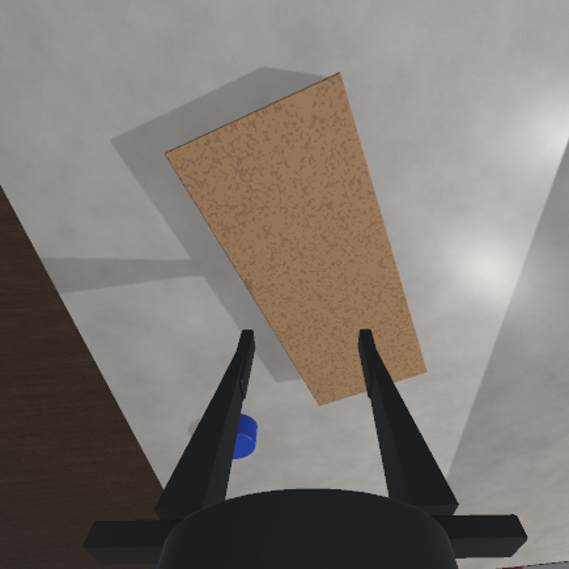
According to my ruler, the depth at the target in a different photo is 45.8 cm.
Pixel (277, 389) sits 32 cm from the camera.
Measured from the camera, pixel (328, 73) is 16.5 cm away.
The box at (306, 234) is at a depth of 18.6 cm.
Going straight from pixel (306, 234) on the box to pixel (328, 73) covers 9.8 cm.
